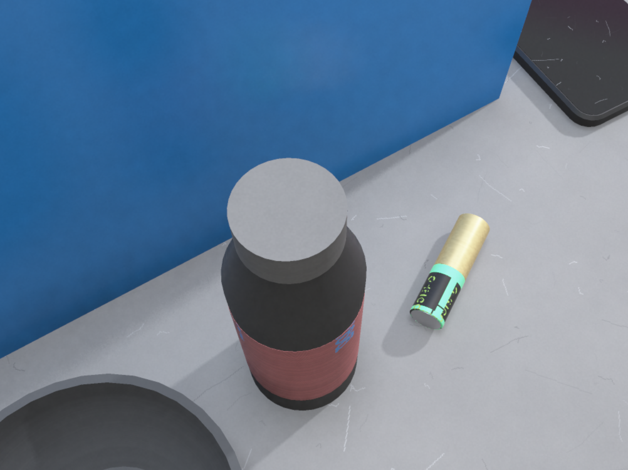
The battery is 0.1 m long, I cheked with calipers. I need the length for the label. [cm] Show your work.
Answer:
Physical span = 10.0 cm (your figure)
There's nothing to calculate: the length is 10.0 cm.
